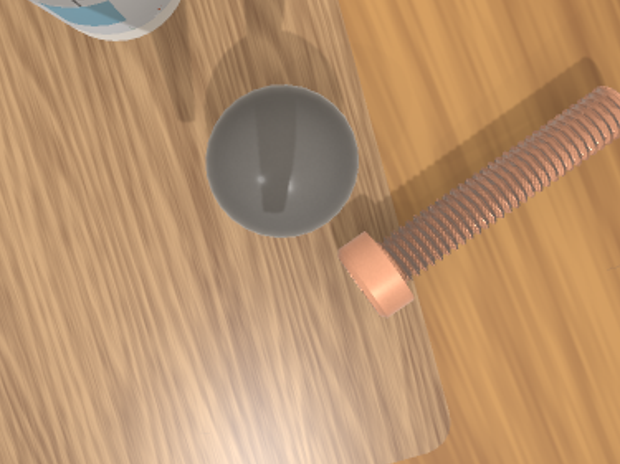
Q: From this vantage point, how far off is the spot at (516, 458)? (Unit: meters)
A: Roughly 0.233 m from the viewpoint.
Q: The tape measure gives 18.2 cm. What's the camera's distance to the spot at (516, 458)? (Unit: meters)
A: The answer is 0.182 m.
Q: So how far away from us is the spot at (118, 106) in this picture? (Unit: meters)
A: That's 0.156 m.
